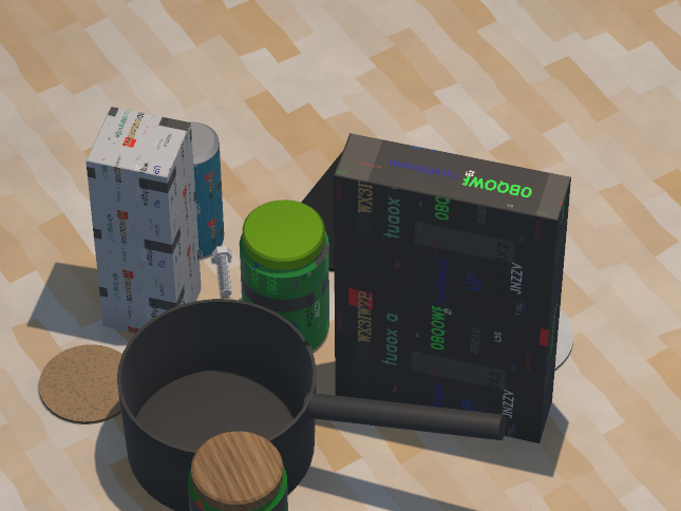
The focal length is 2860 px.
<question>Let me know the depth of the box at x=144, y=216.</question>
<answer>2.46 m.</answer>
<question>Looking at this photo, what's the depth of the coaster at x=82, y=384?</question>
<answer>2.54 m.</answer>
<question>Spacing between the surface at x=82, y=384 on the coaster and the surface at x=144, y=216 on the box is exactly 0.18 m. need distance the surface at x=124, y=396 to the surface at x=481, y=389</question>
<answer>0.31 m.</answer>
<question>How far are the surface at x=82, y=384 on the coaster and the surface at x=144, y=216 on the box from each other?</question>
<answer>0.18 m.</answer>
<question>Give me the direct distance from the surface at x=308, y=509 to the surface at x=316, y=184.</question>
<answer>0.37 m.</answer>
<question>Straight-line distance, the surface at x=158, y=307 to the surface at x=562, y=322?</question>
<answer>0.36 m.</answer>
